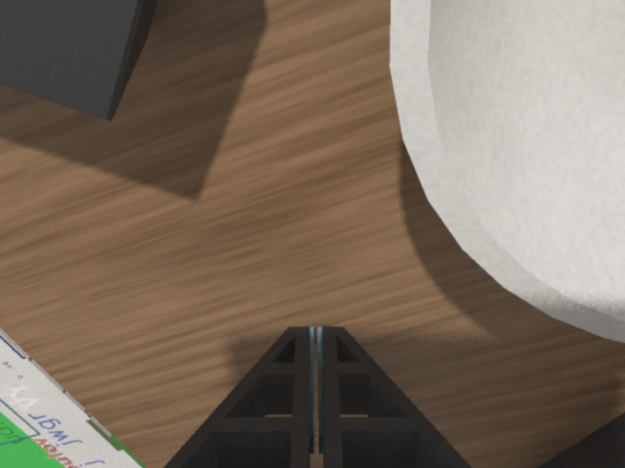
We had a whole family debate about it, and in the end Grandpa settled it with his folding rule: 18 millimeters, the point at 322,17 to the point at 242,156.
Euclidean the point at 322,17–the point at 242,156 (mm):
18
